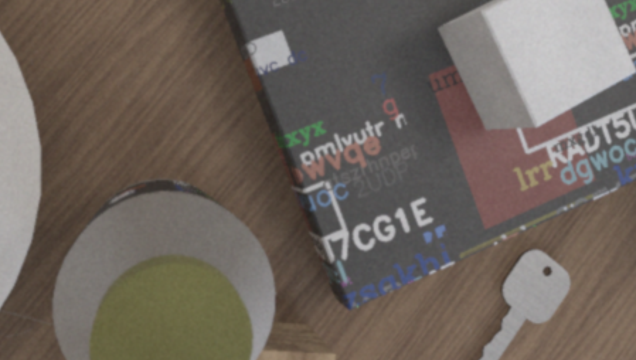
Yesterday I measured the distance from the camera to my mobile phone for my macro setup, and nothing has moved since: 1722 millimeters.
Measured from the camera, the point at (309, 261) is 297 millimeters away.
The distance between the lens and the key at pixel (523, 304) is 312 millimeters.
